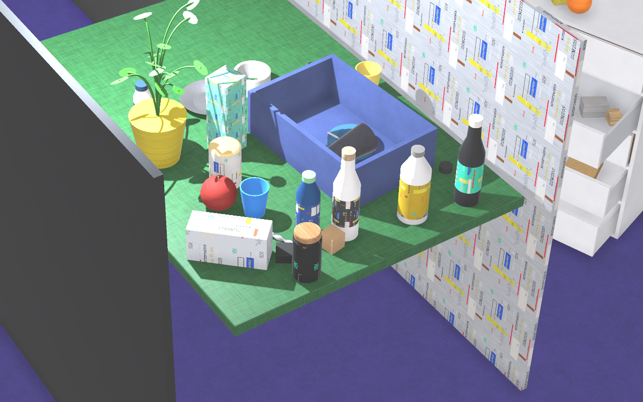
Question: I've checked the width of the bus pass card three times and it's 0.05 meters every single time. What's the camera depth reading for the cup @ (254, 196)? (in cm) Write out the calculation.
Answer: Actual size ≈ 5.7 cm
Endpoints: (241, 197), (267, 197)
Size in pixels = 267 - 241 = 26 px
Focal length ≈ 1440 px
Distance from the camera = focal length × actual size / size in pixels = 1440 × 5.7 / 26 = 315.7 cm
